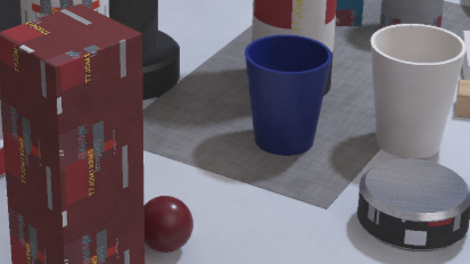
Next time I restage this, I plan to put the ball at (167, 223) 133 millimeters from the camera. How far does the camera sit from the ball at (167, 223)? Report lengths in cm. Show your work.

Actual size ≈ 3.6 cm
Opposite edges: (145, 224), (192, 224)
Size in the image = 192 - 145 = 47 px
Focal length ≈ 1230 px
Distance from the camera = focal length × actual size / size in the image = 1230 × 3.6 / 47 = 94.2 cm
